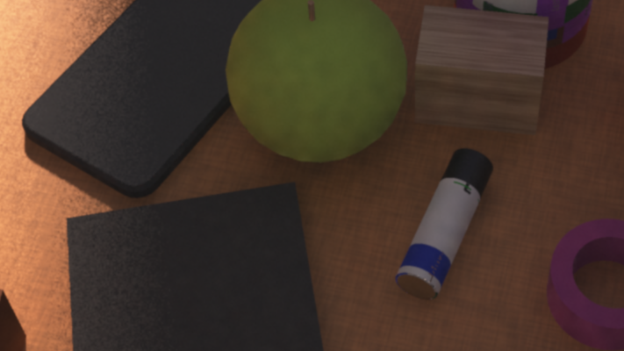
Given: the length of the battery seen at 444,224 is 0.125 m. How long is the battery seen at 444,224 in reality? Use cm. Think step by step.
True size = 12.5 cm (as stated)
So the length is 12.5 cm.
